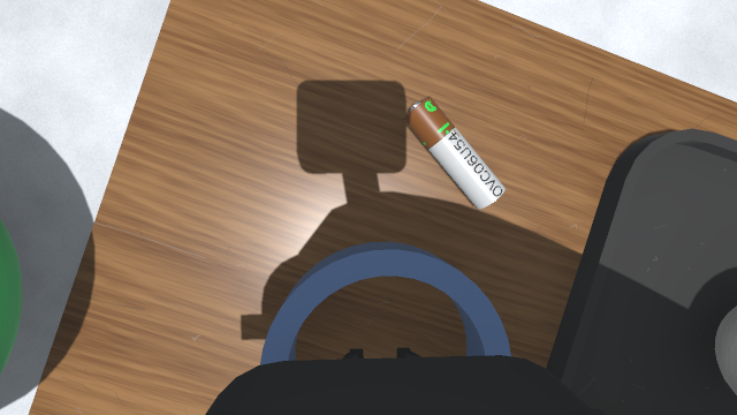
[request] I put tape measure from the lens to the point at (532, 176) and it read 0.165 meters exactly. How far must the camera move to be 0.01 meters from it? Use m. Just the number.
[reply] 0.155
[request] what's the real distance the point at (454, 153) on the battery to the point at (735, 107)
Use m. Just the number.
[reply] 0.137
